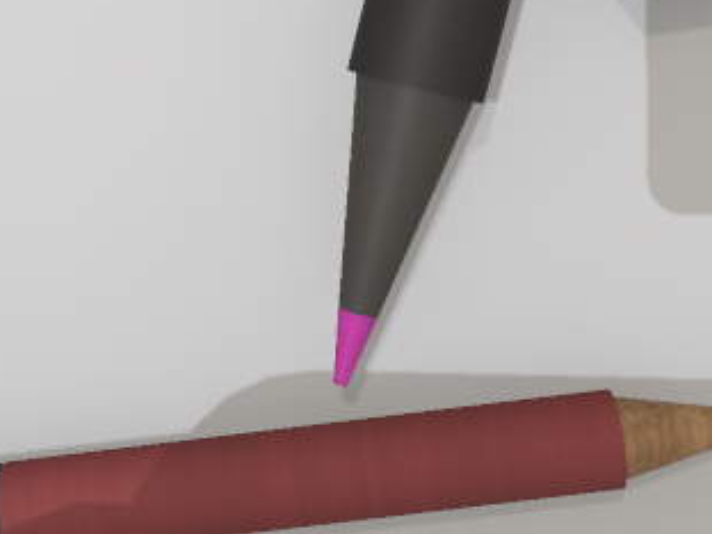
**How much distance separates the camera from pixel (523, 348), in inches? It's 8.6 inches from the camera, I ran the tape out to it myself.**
8.6 inches

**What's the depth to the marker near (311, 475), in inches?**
8.1 inches

